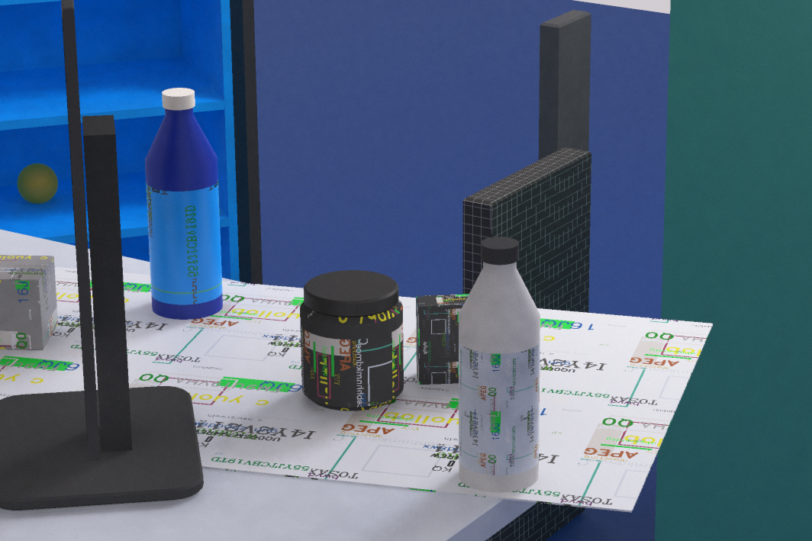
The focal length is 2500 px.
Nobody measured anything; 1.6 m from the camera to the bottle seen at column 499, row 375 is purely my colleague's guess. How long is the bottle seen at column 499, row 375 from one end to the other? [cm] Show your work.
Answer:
Depth ≈ 198.0 cm
Edge pixels: (499, 236), (499, 491)
Apparent span = 491 − 236 = 255 px
True span = depth × apparent span / focal length = 198.0 × 255 / 2500 = 20.2 cm
